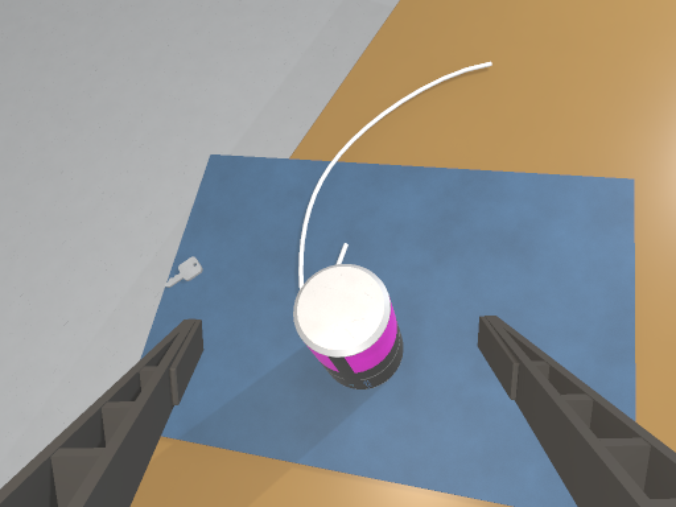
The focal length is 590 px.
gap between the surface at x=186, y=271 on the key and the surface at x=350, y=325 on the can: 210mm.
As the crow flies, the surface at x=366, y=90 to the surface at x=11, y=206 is 1374mm.
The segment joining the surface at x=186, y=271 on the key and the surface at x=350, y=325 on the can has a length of 210mm.
